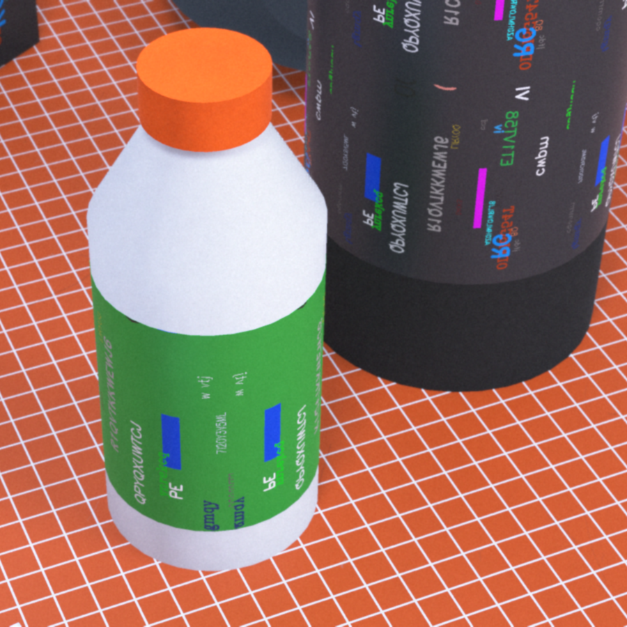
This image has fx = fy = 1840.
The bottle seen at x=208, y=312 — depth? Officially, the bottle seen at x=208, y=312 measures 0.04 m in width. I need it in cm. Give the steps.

Real size ≈ 4.0 cm (your figure)
Opposite edges: (92, 296), (324, 302)
Size in the image = √((324 − 92)² + (302 − 296)²) = 232 px
Distance from the camera = focal length × real size / size in the image = 1840 × 4.0 / 232 = 31.7 cm
